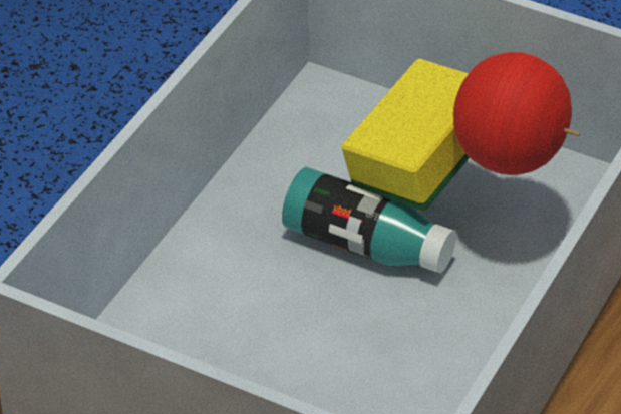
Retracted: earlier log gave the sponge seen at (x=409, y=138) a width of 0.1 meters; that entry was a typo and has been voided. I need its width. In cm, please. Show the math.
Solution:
Depth ≈ 147.4 cm
Endpoints: (371, 192), (457, 94)
Span in pixels = √((457 - 371)² + (192 - 94)²) = 130 px
Focal length ≈ 2200 px
Real span = depth · span in pixels / focal length = 147.4 · 130 / 2200 = 8.7 cm
